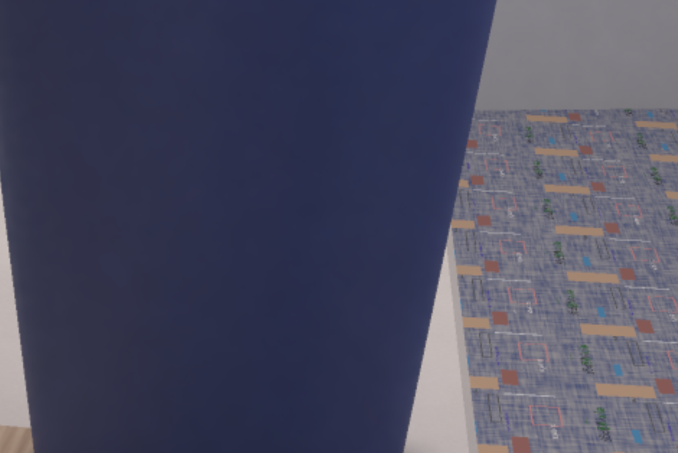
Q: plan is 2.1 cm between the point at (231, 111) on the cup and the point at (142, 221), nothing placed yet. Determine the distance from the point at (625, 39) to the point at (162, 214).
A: 365.4 cm
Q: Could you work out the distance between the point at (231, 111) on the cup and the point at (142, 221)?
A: Looks like 2.3 cm.
